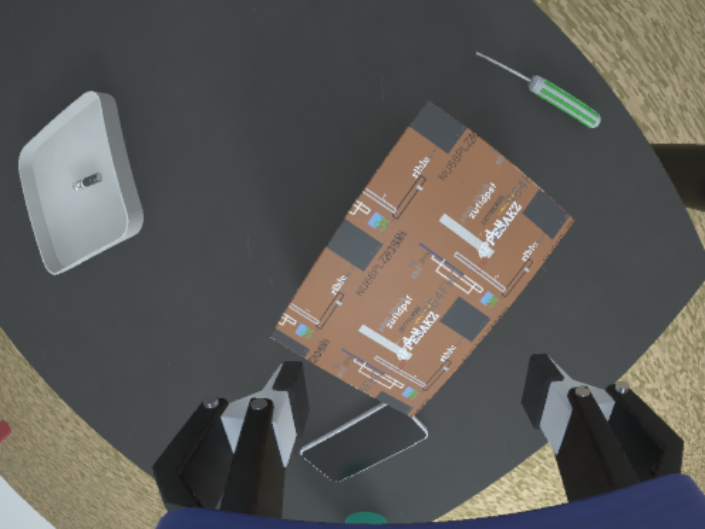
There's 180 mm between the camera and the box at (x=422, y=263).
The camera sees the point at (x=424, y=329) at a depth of 190 mm.
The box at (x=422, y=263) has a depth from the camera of 180 mm.
